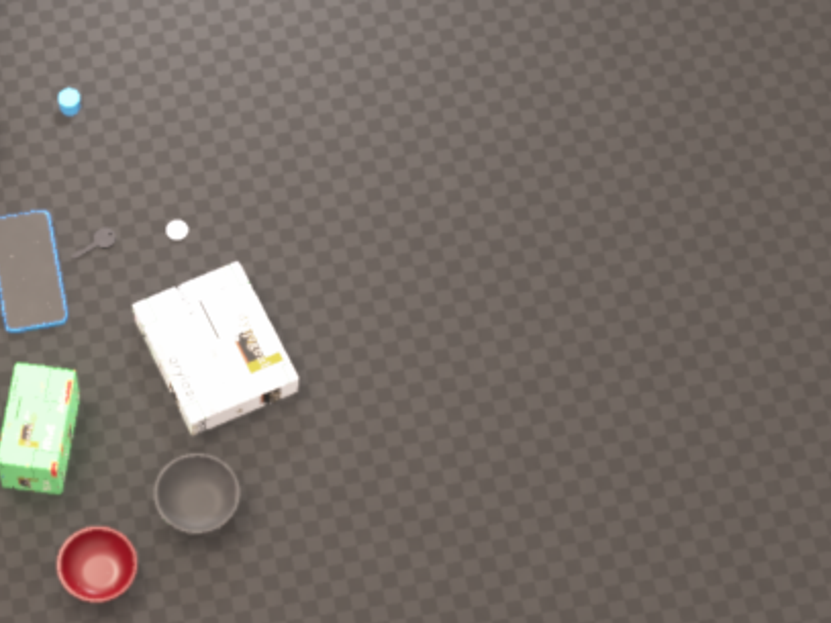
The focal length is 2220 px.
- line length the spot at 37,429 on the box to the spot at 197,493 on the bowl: 0.19 m
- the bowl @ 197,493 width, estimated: 0.09 m
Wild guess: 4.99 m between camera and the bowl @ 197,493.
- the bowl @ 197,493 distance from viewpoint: 2.5 m
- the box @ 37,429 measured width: 0.08 m
